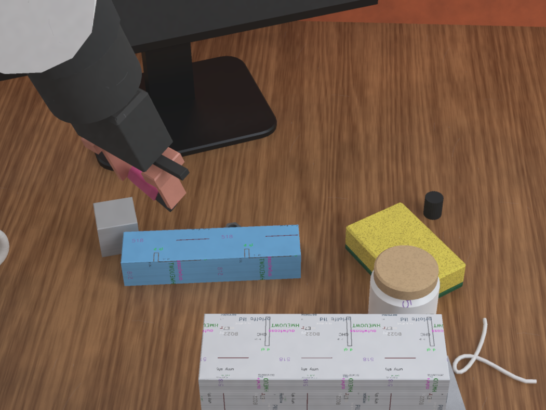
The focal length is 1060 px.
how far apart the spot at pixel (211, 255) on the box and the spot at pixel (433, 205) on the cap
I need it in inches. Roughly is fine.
~10 inches
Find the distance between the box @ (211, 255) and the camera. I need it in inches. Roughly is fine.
43 inches from the camera.
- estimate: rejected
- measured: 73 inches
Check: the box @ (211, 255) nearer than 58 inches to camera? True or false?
False.
